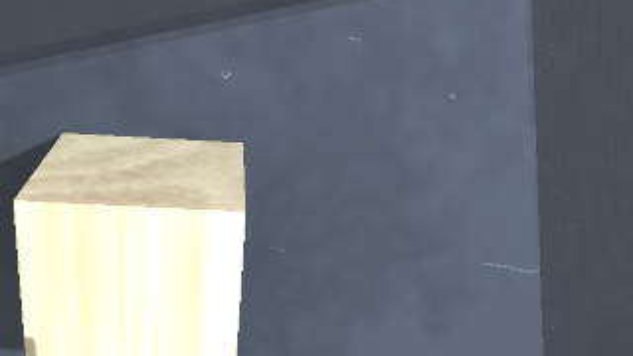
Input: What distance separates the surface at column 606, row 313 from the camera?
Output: Maybe 136.7 centimetres.
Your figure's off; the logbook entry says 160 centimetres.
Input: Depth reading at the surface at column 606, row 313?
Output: The depth is 160 centimetres.
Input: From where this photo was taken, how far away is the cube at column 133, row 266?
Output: It's 17.4 centimetres away.
